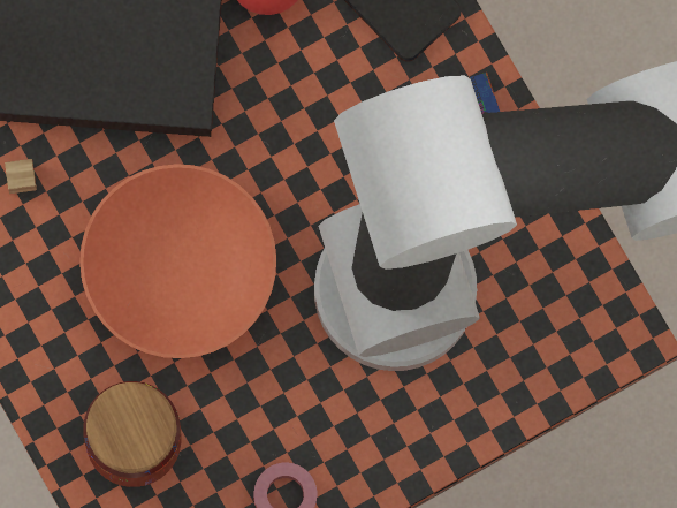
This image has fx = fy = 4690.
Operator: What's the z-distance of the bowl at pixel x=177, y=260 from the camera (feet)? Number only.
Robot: 13.4
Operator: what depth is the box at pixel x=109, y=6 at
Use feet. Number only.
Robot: 13.4
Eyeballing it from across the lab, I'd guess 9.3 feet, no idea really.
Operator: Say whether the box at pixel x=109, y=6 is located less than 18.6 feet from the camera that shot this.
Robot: Yep.
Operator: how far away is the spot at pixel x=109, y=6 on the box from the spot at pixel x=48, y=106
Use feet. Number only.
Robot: 0.3
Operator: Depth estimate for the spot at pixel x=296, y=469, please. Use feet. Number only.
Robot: 13.3
